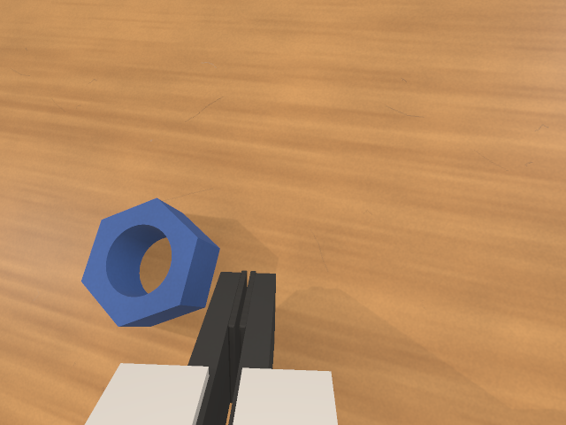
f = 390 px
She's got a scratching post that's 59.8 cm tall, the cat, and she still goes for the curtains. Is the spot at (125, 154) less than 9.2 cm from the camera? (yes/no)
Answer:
No.
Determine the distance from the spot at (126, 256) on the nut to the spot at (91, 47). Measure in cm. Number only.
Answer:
9.5
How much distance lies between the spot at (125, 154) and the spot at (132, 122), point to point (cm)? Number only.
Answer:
1.3
